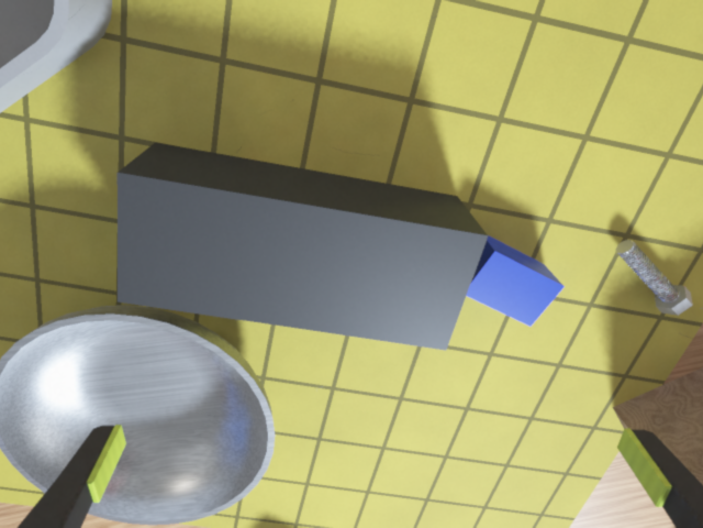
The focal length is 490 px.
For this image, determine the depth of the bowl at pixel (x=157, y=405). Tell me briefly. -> 0.248 metres.
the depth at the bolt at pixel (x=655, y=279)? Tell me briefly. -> Roughly 0.225 metres from the viewpoint.
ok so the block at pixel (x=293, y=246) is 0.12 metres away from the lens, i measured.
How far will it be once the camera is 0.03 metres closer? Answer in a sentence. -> That comes to 0.09 metres.
